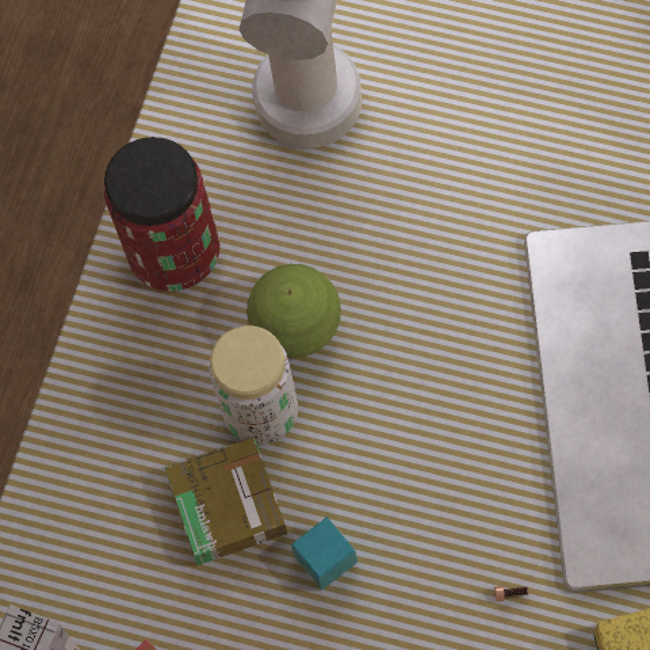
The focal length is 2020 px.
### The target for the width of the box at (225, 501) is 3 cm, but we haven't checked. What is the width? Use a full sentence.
The physical width of the box at (225, 501) comes out to 8 cm.

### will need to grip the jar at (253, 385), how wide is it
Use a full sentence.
The jar at (253, 385) measures 6 cm across.

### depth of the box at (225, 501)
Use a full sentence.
The z-distance from the camera to the box at (225, 501) is 165 cm.

